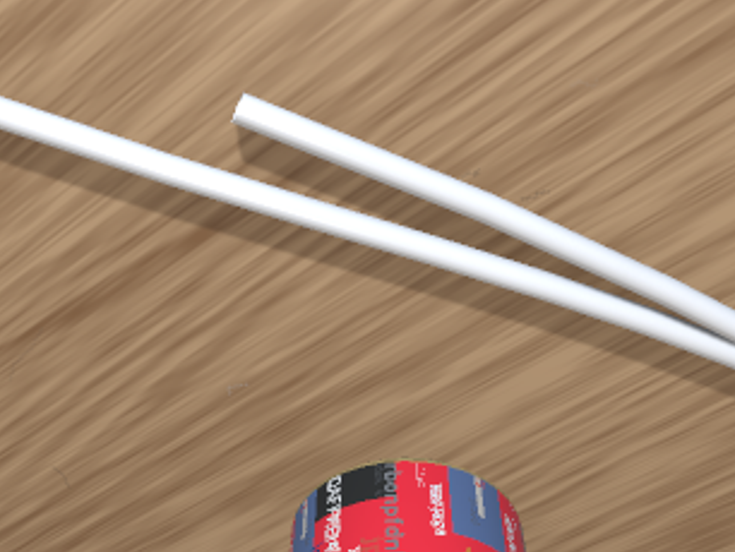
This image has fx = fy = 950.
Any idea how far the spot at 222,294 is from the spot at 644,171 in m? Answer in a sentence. It comes to 0.102 m.
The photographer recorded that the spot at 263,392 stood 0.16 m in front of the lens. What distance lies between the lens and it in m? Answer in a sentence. It's 0.16 m away.
